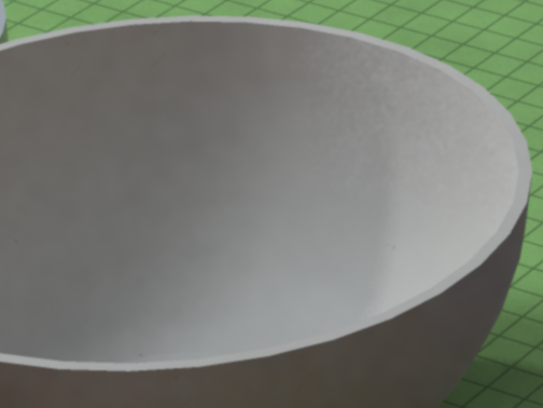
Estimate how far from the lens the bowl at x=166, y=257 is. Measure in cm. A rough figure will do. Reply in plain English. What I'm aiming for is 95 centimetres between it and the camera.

The bowl at x=166, y=257 sits about 92 centimetres away.

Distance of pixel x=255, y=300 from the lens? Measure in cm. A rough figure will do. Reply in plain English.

Pixel x=255, y=300 sits about 91 centimetres away.

